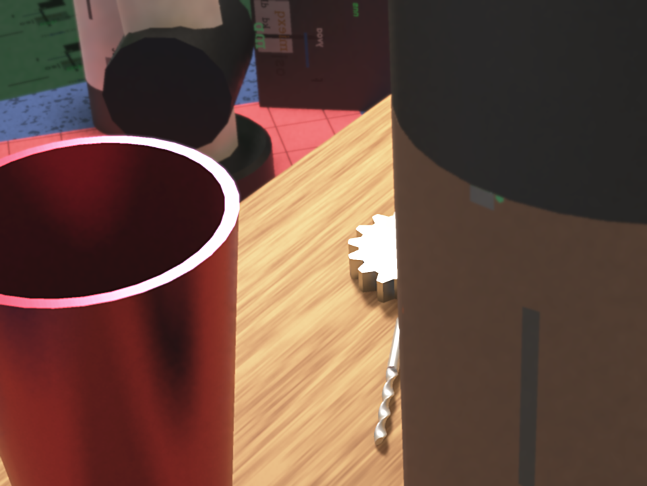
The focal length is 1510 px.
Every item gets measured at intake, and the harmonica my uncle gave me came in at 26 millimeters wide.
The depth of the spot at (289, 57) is 1182 millimeters.
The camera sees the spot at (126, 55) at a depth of 1007 millimeters.
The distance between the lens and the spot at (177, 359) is 329 millimeters.
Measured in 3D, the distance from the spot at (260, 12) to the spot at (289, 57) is 43 millimeters.
